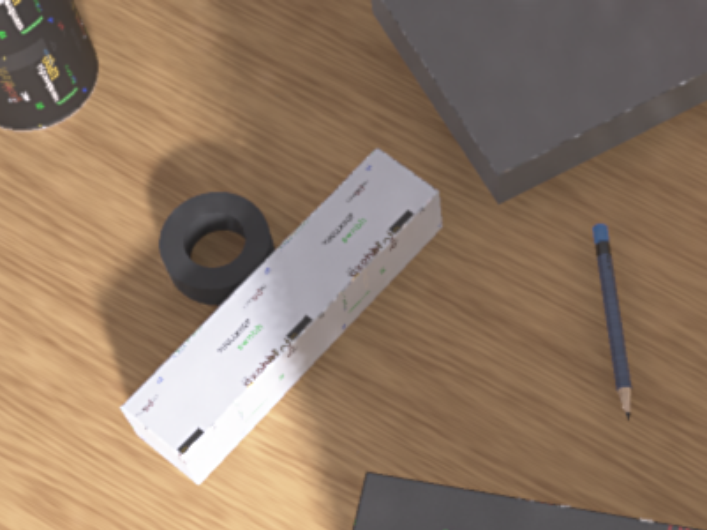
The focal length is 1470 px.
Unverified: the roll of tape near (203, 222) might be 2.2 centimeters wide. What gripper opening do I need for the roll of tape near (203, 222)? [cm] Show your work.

Depth ≈ 75.1 cm
Endpoints: (173, 281), (251, 202)
Apparent size = √((251 - 173)² + (281 - 202)²) = 111 px
Physical size = depth × apparent size / focal length = 75.1 × 111 / 1470 = 5.7 cm
